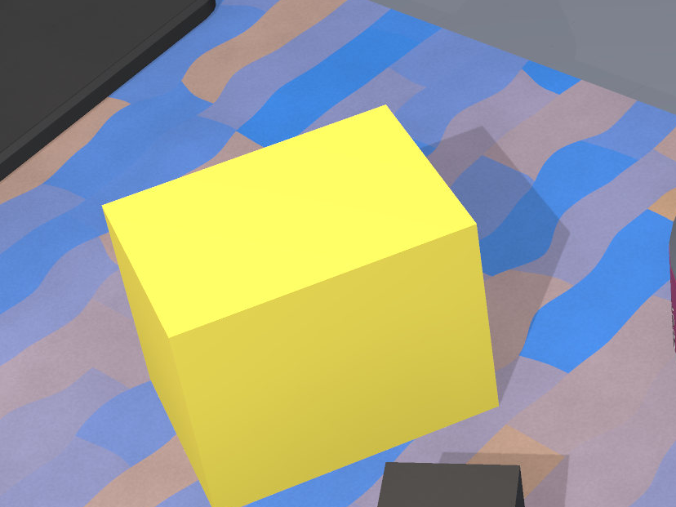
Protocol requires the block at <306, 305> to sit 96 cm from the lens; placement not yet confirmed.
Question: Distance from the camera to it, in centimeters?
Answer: approx. 42.3 cm

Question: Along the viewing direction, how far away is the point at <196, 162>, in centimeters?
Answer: approx. 55.4 cm

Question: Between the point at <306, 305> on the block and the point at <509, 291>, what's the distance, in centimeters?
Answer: approx. 8.7 cm

